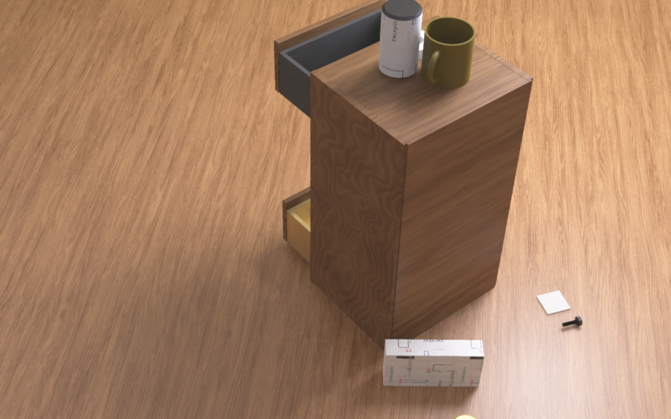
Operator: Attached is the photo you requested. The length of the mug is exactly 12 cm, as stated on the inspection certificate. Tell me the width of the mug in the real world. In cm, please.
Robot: 8 cm
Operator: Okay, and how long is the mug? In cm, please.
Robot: 12 cm
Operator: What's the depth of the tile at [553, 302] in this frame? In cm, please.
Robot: 206 cm
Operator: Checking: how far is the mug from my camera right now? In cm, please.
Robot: 168 cm
